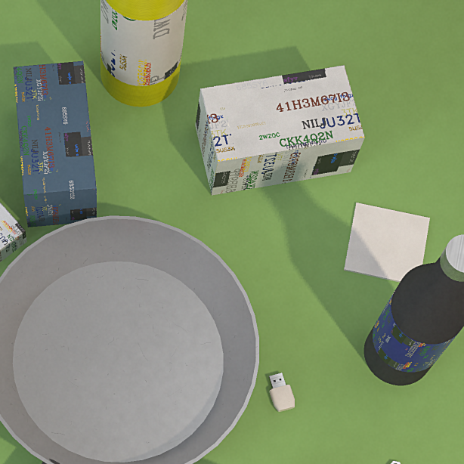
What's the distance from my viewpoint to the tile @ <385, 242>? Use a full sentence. The distance from the camera to the tile @ <385, 242> is 1.186 m.
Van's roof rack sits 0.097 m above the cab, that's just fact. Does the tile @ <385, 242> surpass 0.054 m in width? Yep
